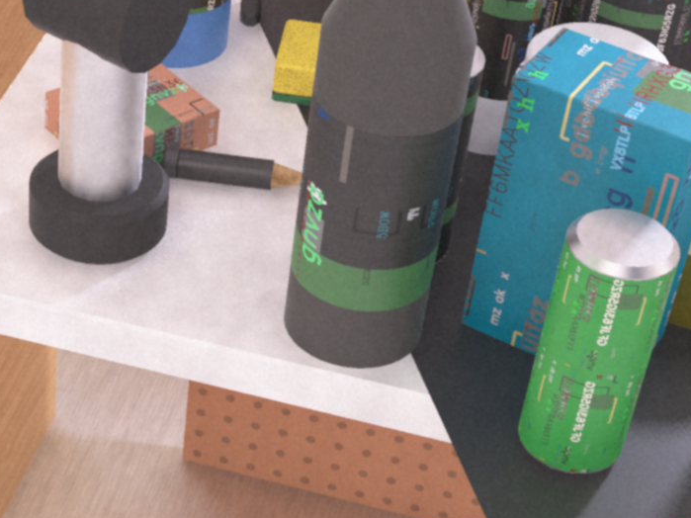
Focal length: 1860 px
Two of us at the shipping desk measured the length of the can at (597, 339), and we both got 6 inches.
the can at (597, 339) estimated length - 6 inches
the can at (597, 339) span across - 2 inches
